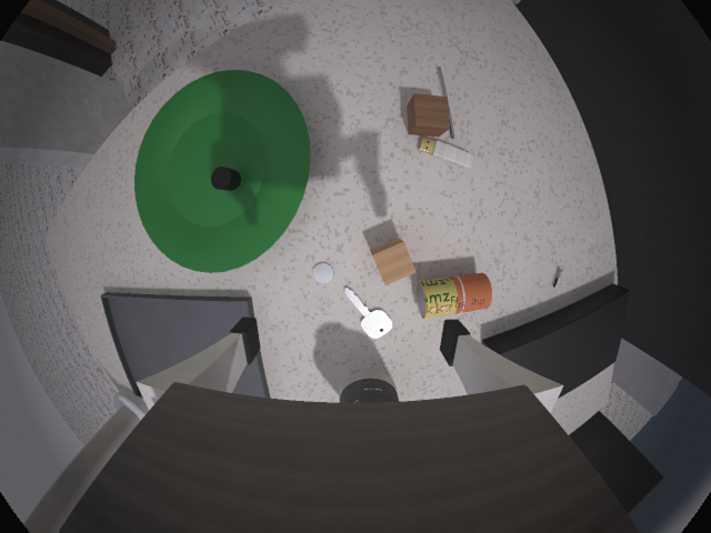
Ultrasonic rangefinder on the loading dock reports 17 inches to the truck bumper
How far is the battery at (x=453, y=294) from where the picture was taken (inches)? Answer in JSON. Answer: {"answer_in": 7.9}
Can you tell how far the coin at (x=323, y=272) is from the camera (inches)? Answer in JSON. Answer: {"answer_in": 8.9}
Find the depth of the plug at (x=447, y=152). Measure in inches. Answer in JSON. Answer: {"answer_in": 7.8}
